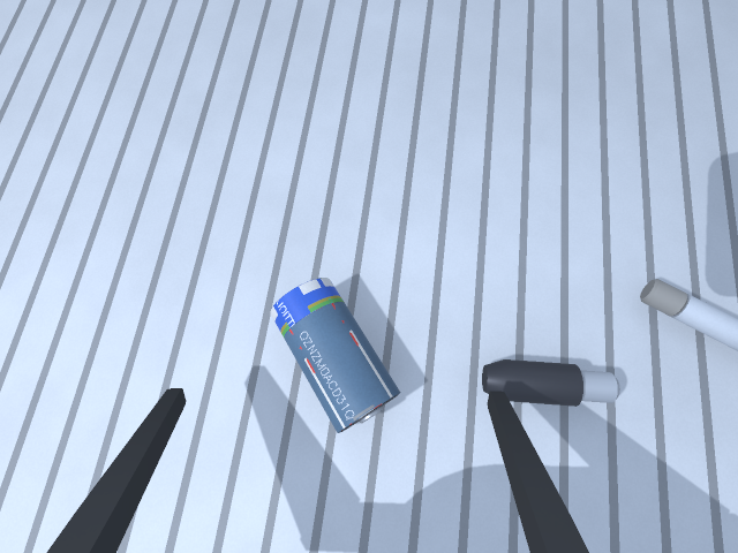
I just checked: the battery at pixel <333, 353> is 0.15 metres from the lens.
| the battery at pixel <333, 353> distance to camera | 0.15 metres |
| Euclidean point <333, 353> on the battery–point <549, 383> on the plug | 0.08 metres |
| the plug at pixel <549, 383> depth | 0.15 metres |
